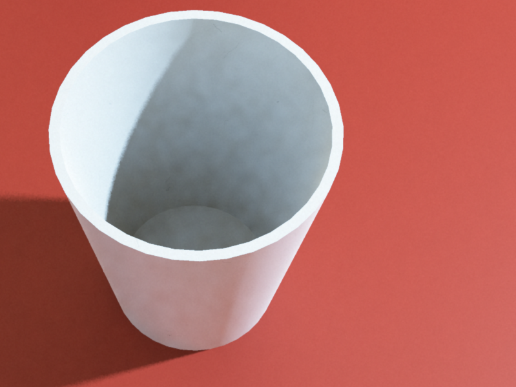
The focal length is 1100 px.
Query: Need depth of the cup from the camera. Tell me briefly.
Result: Close to 38.5cm.
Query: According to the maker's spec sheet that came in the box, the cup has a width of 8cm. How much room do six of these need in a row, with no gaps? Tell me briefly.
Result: That would be 48cm.
